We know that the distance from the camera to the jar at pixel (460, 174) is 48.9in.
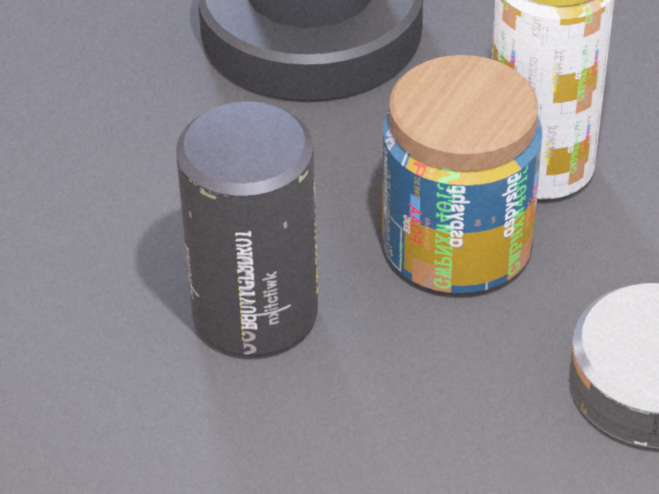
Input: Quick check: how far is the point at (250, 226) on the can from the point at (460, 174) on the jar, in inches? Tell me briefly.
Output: It comes to 5.9in.
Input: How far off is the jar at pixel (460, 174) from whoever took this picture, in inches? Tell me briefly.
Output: I'll go with the given 48.9in.
